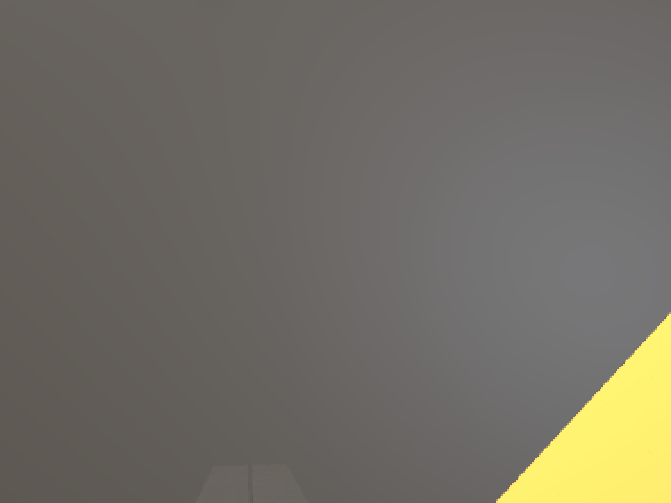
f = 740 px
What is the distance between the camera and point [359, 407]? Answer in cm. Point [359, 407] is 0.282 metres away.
28.2 cm

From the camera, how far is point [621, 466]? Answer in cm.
104.2 cm

